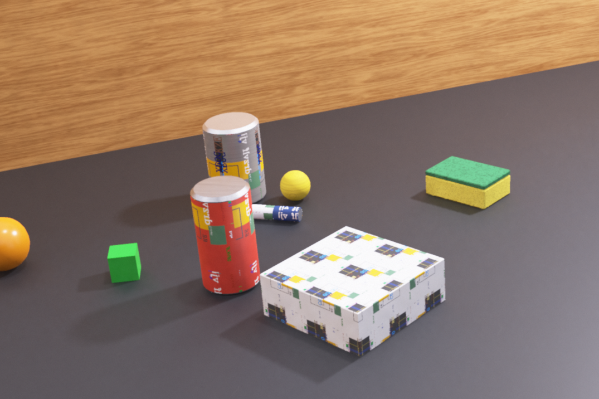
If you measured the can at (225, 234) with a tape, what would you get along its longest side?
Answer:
~134 millimeters
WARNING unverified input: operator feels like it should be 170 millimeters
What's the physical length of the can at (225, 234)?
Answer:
~134 millimeters
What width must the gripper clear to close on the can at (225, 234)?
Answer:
~65 millimeters
